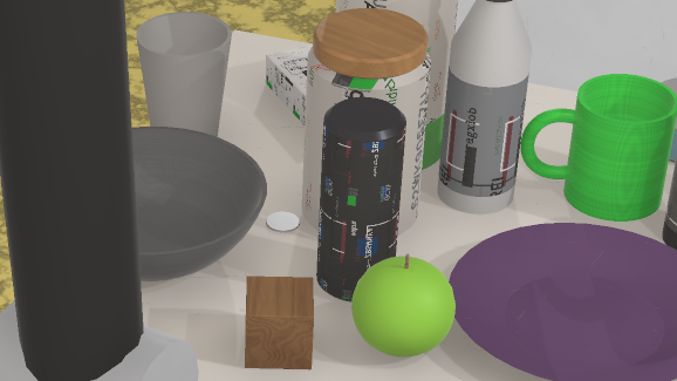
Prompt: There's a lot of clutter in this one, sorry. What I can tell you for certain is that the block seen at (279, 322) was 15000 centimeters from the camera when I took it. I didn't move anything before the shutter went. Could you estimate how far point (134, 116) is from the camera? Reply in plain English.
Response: It's 292.8 centimeters away.

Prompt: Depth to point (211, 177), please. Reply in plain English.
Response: It's roughly 126.3 centimeters from the lens.

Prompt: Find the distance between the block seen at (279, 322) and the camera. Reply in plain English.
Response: That 15000 centimeters doesn't fit this picture. I'd estimate 110.5 centimeters.

